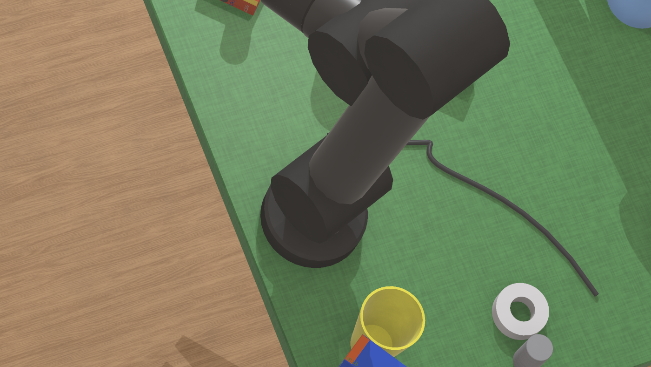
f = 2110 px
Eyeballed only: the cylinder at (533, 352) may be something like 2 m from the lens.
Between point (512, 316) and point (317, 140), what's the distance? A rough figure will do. 0.3 m.
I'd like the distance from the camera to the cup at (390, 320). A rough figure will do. 2.5 m.
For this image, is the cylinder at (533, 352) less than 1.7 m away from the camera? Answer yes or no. No.
